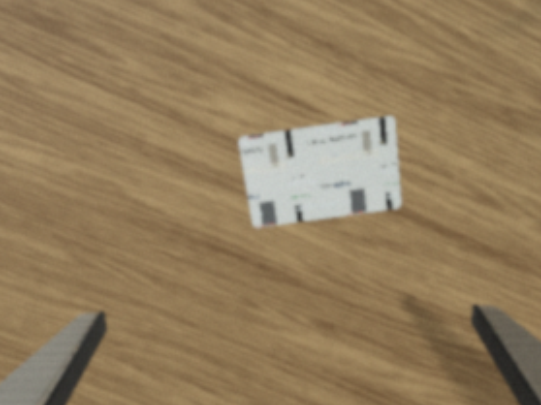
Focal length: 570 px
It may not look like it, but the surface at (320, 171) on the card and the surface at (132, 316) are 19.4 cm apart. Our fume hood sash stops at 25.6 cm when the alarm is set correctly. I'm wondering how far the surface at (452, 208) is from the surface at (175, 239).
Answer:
roughly 21.5 cm
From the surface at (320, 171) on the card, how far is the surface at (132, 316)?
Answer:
19.4 cm
